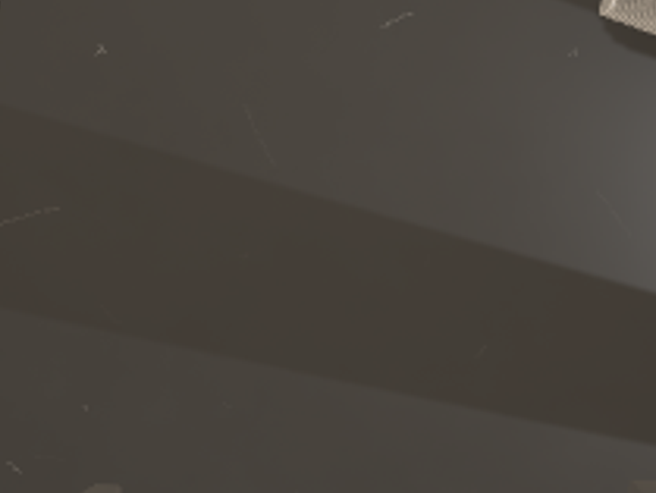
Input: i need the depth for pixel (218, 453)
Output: Approx. 38.2 cm
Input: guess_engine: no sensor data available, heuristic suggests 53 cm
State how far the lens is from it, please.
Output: Approx. 38.2 cm
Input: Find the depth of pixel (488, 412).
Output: Approx. 37.7 cm
